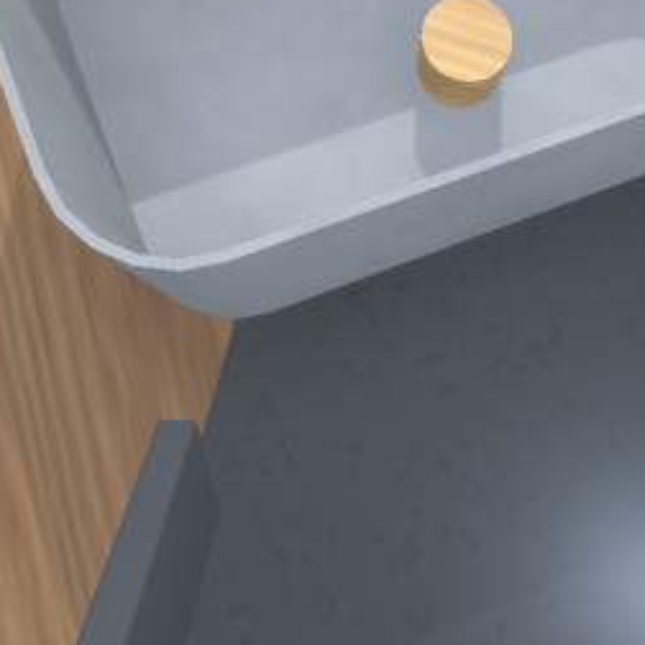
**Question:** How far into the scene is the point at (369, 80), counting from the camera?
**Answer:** 26.9 cm

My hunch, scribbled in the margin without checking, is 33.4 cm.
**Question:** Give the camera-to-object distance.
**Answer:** 26.9 cm

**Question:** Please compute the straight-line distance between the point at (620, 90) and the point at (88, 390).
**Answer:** 20.2 cm

